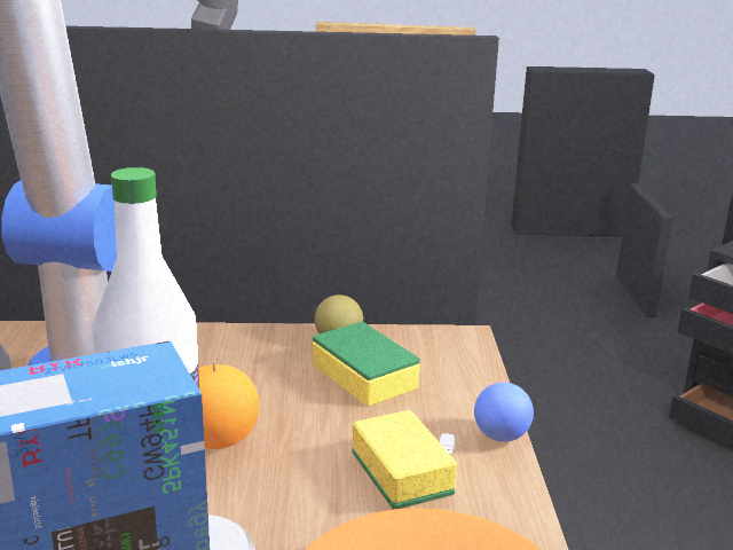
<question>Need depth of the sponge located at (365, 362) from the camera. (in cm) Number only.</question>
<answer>93.7</answer>
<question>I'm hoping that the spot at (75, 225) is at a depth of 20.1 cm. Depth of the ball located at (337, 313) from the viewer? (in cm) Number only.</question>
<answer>102</answer>
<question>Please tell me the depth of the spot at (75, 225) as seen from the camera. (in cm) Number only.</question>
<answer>83</answer>
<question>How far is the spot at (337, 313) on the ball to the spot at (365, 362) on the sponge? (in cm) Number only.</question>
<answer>10.1</answer>
